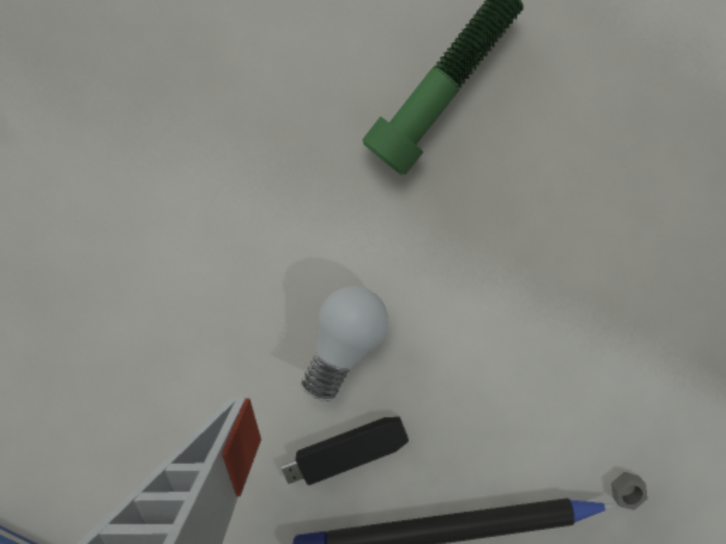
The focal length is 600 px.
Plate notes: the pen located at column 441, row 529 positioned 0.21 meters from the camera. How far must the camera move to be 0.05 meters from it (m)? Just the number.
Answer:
0.16
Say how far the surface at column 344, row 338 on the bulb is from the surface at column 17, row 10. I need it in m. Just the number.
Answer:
0.127
